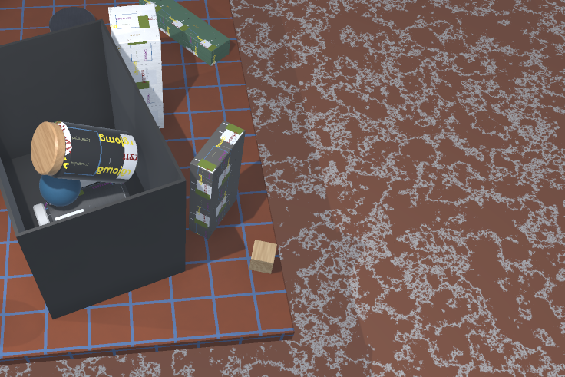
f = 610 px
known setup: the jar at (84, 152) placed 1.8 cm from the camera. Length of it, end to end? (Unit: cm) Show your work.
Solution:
1.8 cm can't be right, so I'll go by the picture.
Depth ≈ 81.6 cm
Opposite edges: (31, 146), (137, 158)
Size in the image = sqrt((137 - 31)^2 + (158 - 146)^2) = 107 px
Physical size = depth * size in the image / focal length = 81.6 * 107 / 610 = 14.3 cm
